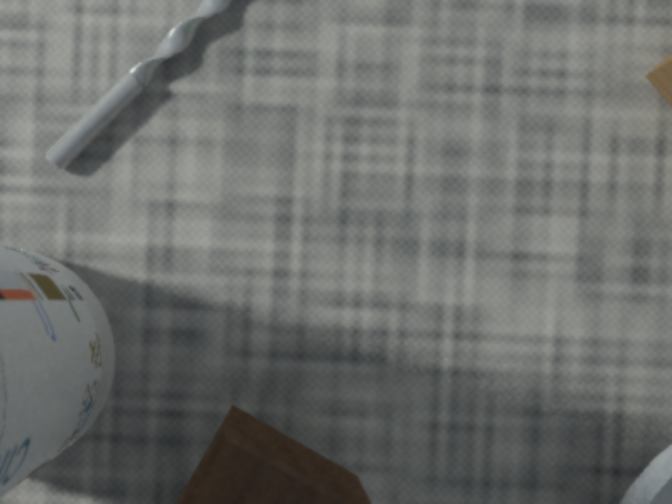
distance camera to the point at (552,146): 0.19m
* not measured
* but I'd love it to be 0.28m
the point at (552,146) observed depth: 0.19m
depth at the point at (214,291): 0.18m
